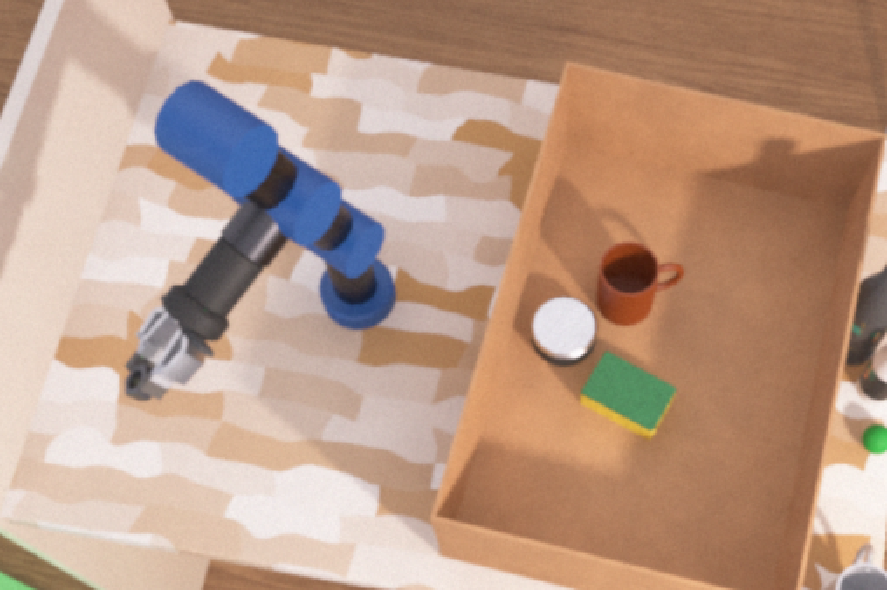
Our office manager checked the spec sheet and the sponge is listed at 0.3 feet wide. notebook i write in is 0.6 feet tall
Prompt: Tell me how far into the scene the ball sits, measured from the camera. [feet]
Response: It's 4.2 feet away.

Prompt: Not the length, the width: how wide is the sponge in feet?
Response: 0.3 feet wide.

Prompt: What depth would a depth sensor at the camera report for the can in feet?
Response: 4.3 feet.

